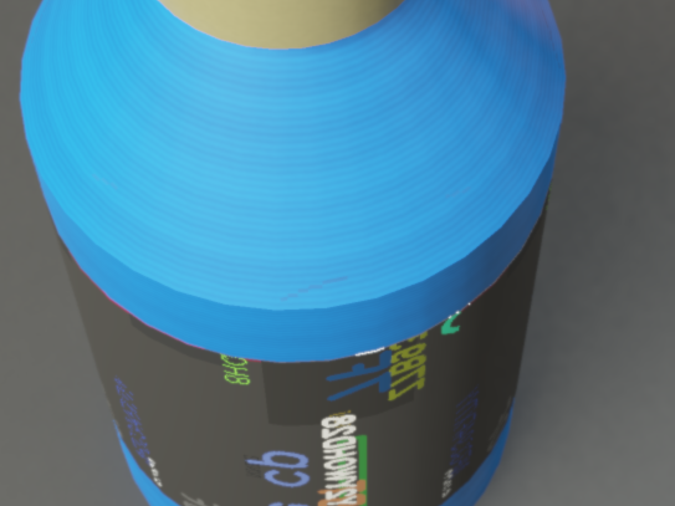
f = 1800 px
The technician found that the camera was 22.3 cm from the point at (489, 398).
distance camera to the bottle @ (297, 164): 17.1 cm.
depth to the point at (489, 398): 22.3 cm.
